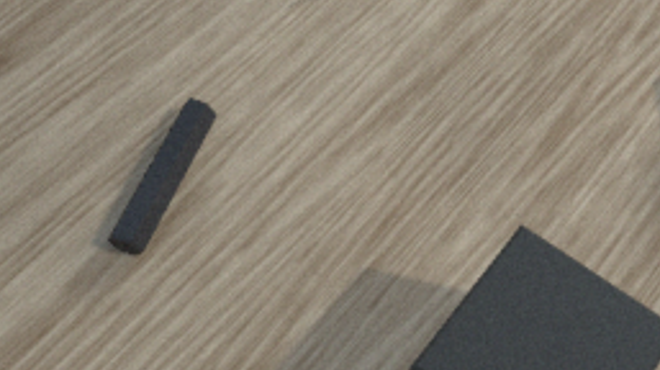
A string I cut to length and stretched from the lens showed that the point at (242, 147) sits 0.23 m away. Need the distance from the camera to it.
0.23 m
